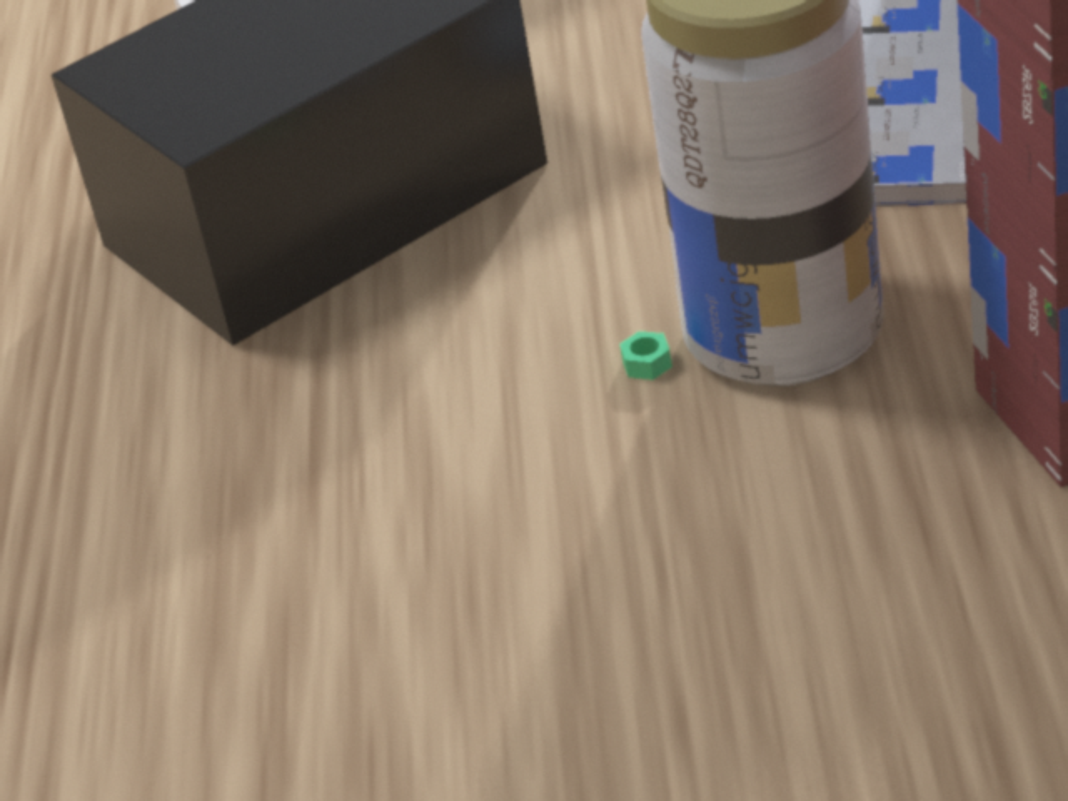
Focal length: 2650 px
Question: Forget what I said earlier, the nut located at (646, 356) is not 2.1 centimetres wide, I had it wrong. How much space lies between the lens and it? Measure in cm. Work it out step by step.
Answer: Actual span ≈ 1.6 cm
Opposite edges: (623, 359), (669, 351)
Span in the image = √((669 - 623)² + (359 - 351)²) = 47 px
Depth = focal length · actual span / span in the image = 2650 · 1.6 / 47 = 90.2 cm
